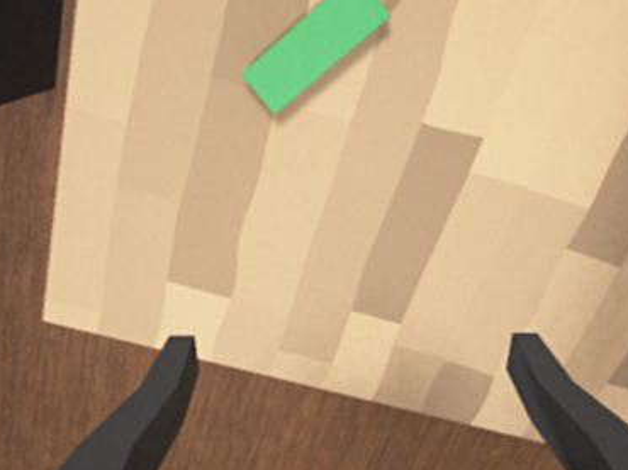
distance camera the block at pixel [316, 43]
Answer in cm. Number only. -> 38.7
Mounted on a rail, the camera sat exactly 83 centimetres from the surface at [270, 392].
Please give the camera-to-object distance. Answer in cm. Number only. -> 83
